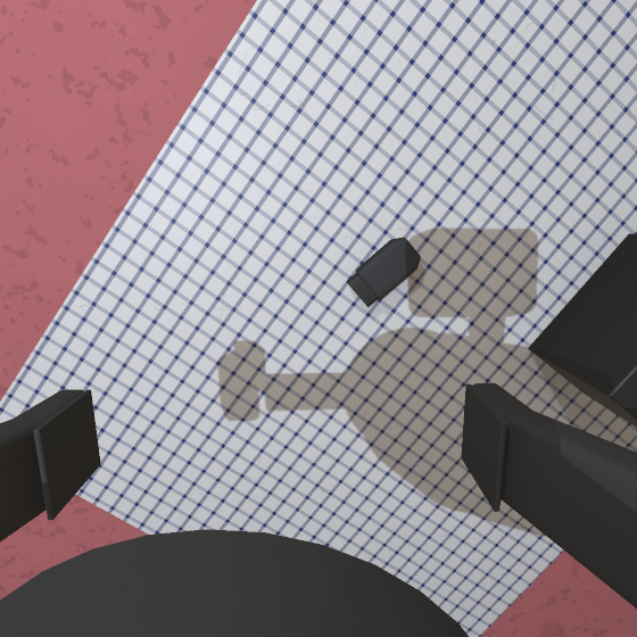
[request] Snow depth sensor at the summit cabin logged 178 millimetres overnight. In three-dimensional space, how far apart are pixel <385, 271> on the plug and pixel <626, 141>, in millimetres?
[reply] 151 millimetres
